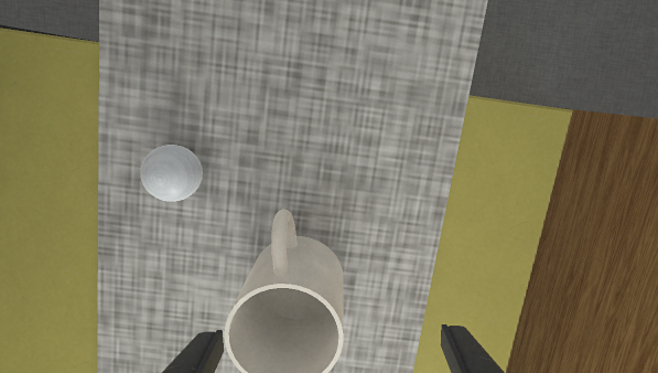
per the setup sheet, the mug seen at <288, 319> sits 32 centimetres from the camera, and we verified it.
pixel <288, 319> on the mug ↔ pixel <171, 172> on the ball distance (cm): 14.5
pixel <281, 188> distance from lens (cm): 29.9
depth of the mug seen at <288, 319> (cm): 32
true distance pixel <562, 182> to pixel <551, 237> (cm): 11
